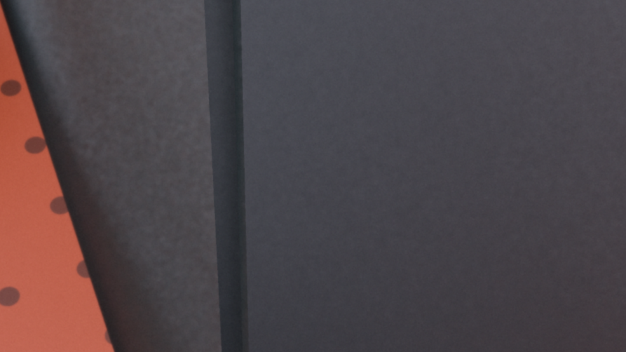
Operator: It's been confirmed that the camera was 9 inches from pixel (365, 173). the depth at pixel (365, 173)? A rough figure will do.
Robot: 9 inches.
